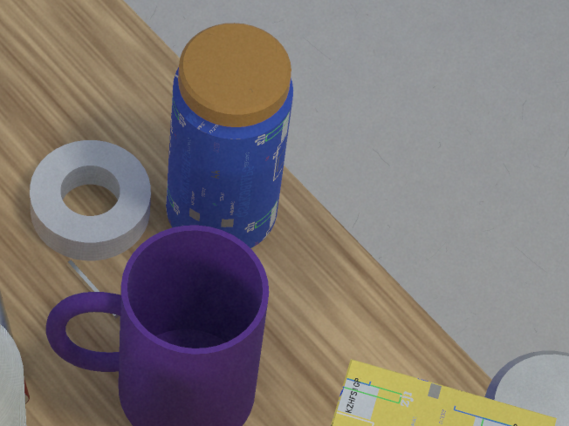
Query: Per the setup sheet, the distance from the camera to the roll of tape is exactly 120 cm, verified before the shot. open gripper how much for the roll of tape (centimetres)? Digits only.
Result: 6
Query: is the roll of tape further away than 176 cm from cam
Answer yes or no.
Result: no
